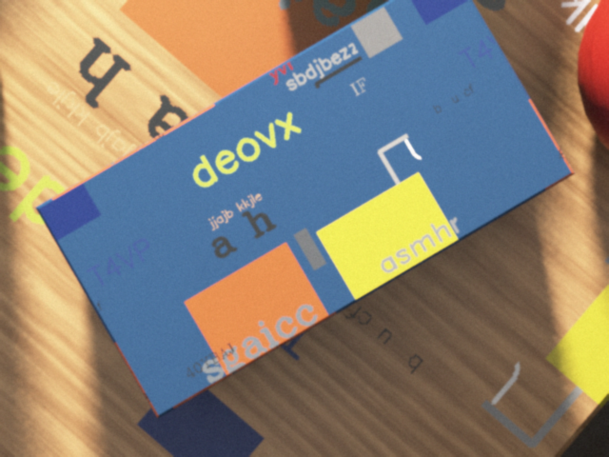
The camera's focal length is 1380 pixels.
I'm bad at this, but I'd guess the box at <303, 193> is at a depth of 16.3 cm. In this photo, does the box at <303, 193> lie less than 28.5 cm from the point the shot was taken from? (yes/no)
No.

